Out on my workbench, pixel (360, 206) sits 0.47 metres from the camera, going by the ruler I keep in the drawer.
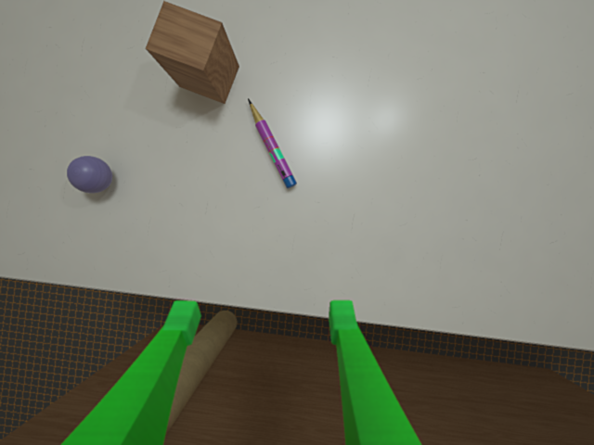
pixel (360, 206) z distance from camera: 0.47 metres.
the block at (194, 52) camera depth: 0.373 metres.
